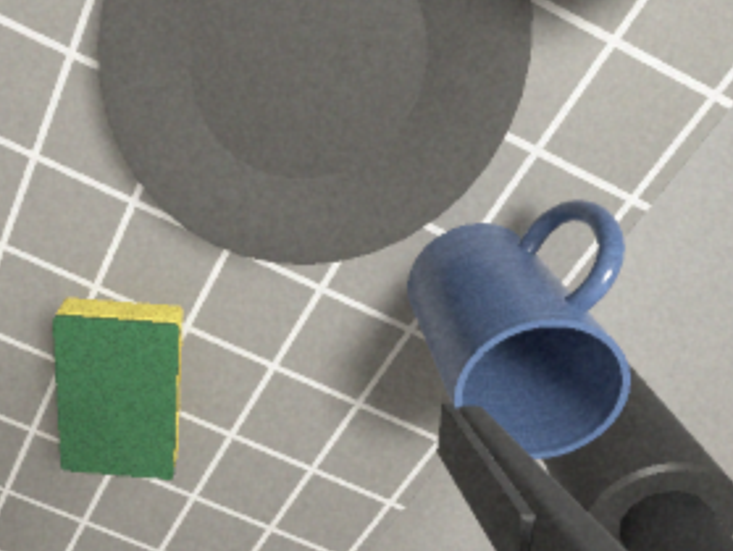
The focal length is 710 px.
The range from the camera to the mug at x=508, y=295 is 329 mm.
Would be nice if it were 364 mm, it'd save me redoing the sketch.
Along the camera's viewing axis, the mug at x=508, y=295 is 329 mm out.
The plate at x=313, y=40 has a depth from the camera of 349 mm.
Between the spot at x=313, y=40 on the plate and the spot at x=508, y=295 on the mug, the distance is 149 mm.
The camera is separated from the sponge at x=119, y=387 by 386 mm.
